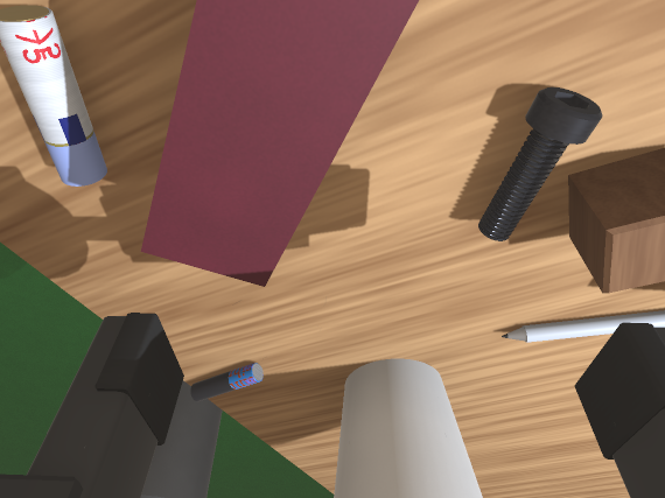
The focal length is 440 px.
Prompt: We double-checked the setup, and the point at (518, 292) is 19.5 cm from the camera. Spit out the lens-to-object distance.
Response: 19.5 cm.

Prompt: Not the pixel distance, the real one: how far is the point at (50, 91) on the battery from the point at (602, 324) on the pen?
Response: 22.9 cm.

